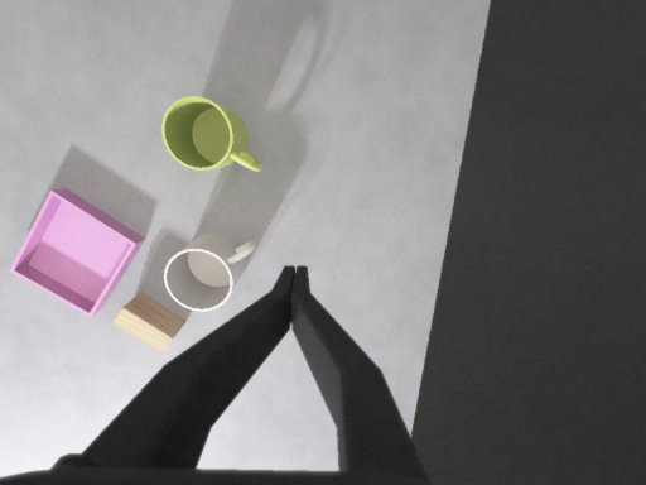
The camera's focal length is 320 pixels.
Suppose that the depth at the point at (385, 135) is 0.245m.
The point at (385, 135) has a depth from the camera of 0.245m.
